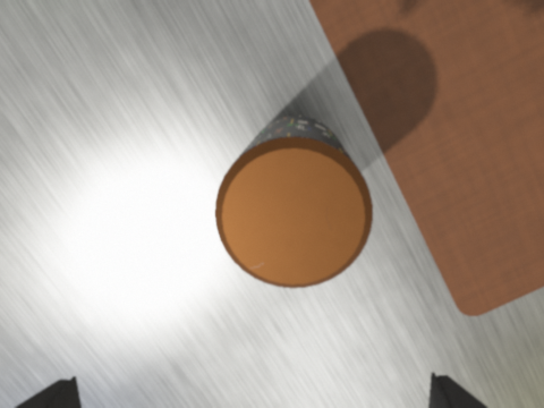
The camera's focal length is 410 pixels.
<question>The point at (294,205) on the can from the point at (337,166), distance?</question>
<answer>0.023 metres</answer>
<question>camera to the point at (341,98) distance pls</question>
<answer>0.271 metres</answer>
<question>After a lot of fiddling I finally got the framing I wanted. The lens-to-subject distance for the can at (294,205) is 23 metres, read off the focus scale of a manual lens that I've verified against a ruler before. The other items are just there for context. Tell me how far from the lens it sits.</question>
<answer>About 0.167 metres, going by the photo. Is 23 metres a typo?</answer>
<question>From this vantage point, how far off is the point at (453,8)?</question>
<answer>0.25 metres</answer>
